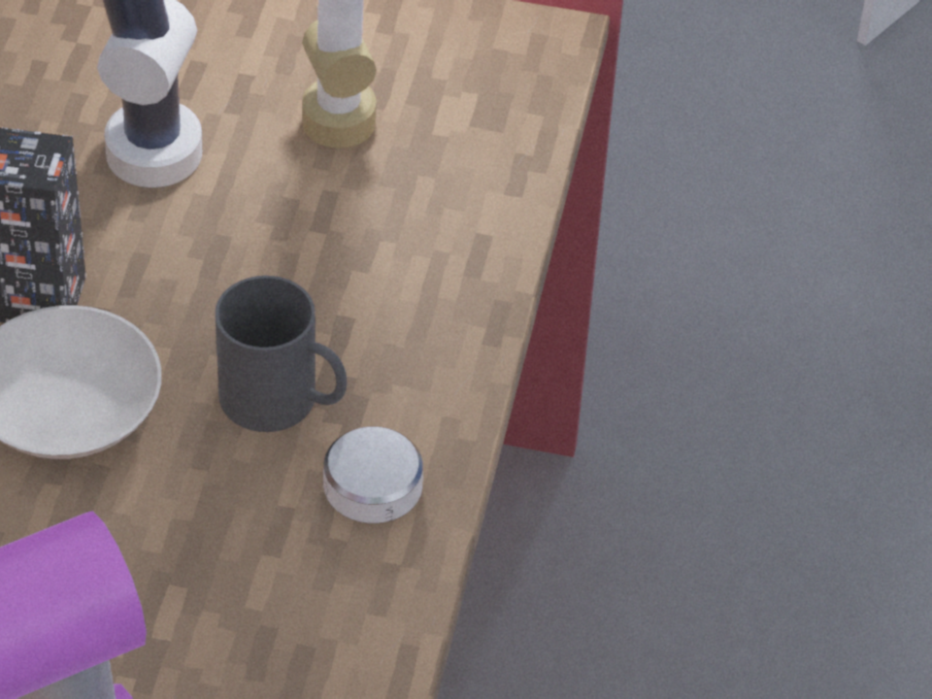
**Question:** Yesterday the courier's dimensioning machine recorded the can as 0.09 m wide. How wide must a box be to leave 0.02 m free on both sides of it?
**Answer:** That would be 0.13 m.

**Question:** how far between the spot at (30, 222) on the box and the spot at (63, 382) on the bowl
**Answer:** The straight-line distance between the spot at (30, 222) on the box and the spot at (63, 382) on the bowl is 0.16 m.

